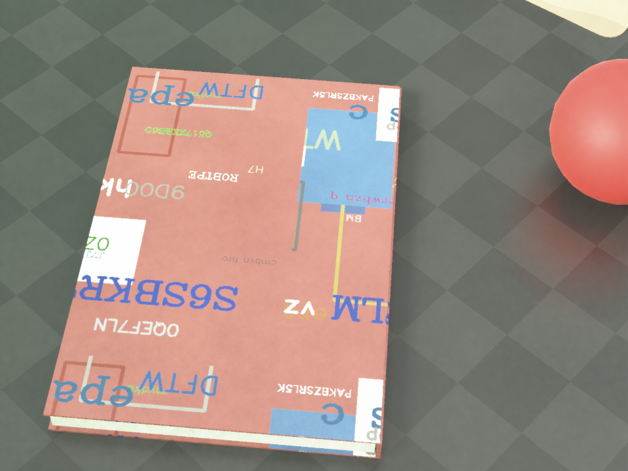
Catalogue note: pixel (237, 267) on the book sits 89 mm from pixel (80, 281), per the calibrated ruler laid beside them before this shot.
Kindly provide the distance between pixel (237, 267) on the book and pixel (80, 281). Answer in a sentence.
The answer is 89 mm.
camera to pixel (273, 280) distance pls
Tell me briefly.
Depth: 662 mm.
